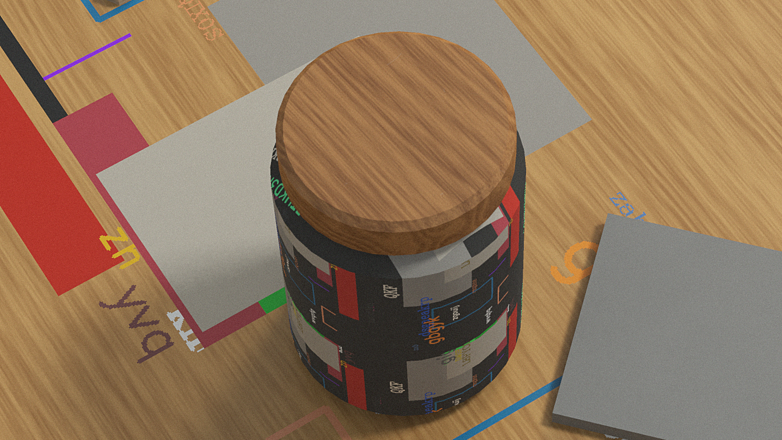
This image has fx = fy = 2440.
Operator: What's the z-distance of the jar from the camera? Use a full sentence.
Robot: The distance from the camera to the jar is 23.5 inches.
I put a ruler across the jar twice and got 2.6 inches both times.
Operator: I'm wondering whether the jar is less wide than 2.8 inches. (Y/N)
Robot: Y
